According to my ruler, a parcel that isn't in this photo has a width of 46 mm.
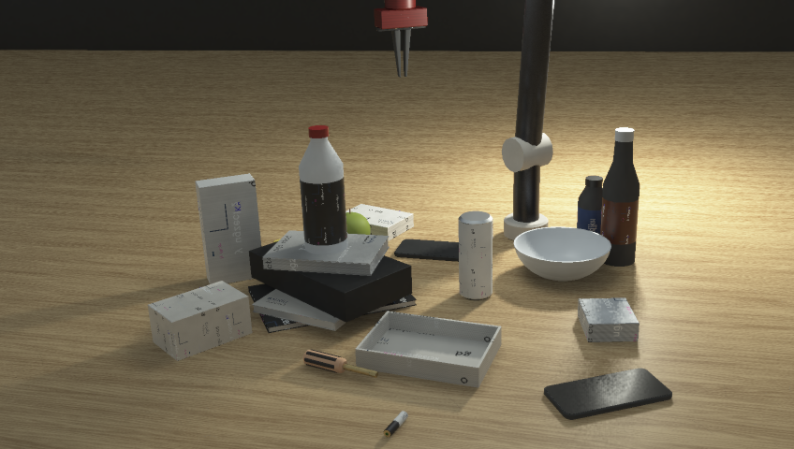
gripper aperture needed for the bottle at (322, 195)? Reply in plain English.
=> Somewhere near 65 mm.
